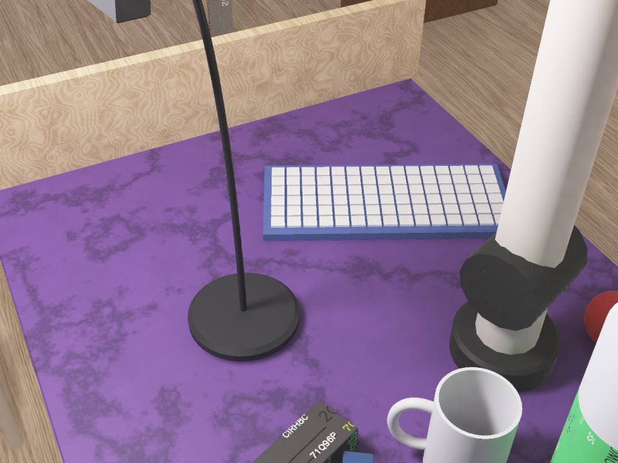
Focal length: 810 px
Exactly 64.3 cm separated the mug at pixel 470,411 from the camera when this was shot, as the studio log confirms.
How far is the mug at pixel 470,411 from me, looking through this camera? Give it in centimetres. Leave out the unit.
64.3
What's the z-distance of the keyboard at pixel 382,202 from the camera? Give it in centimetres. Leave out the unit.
86.1
